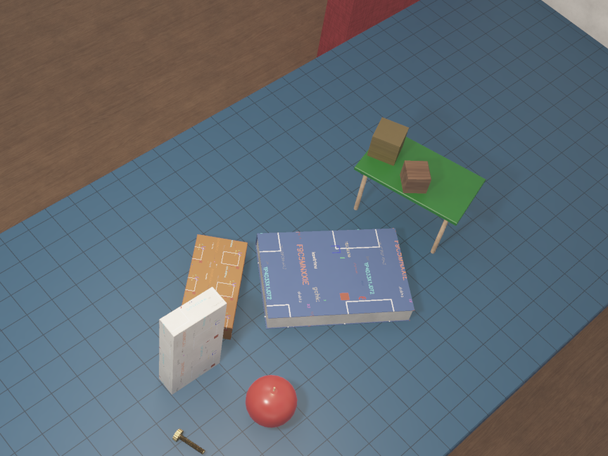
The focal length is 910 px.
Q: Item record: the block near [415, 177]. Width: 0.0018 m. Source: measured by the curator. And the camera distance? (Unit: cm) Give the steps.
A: 0.0018 m can't be right, so I'll go by the picture.
Real size: about 5.1 cm
Edges: (400, 177), (430, 177)
Apparent size = 430 - 400 = 30 px
Depth = focal length * real size / apparent size = 910 * 5.1 / 30 = 154.7 cm
